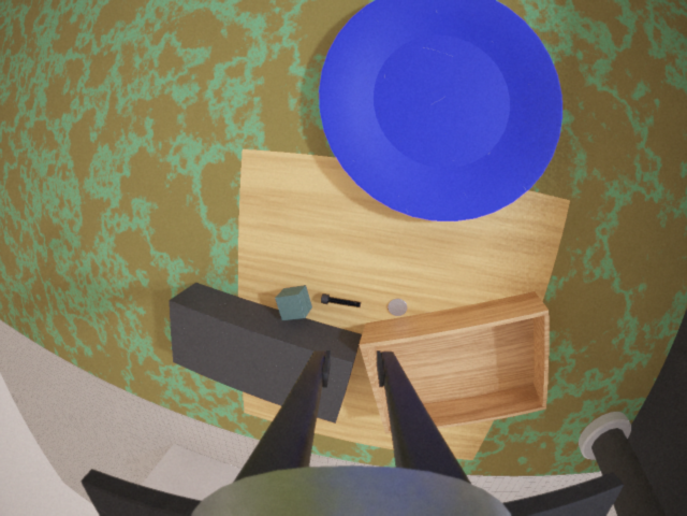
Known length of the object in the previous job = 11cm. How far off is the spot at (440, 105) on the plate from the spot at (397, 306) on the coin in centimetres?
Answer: Looks like 22.2cm.
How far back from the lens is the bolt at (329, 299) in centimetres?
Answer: Estimated at 39.1cm.
